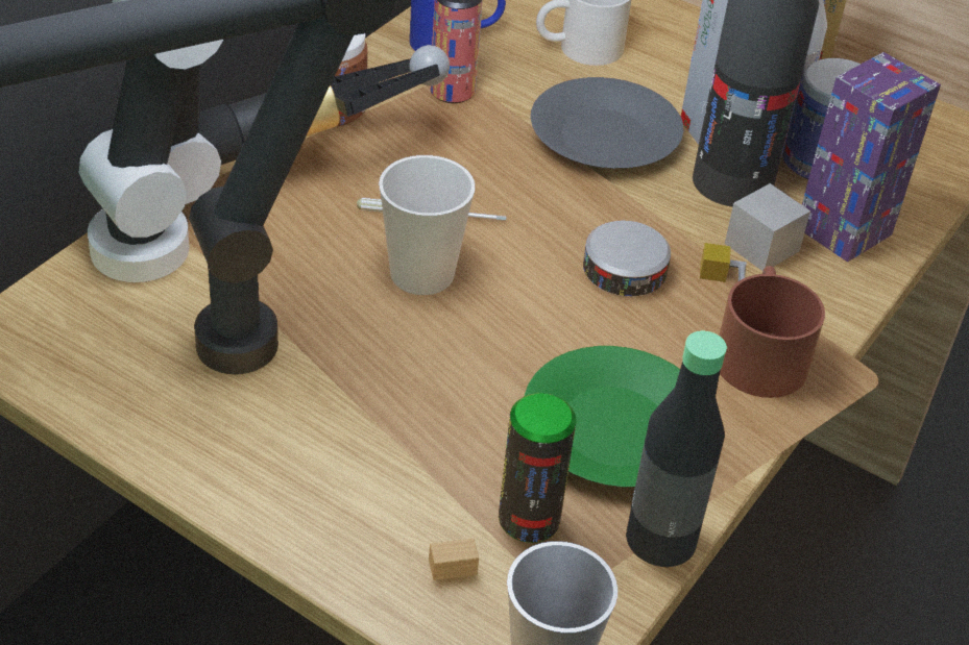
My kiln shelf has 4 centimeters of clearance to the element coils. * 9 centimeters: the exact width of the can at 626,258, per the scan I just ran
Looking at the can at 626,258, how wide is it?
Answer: 9 centimeters
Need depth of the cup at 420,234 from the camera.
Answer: ~156 centimeters
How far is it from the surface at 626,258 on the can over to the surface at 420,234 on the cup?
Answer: ~23 centimeters
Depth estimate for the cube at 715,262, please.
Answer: ~165 centimeters
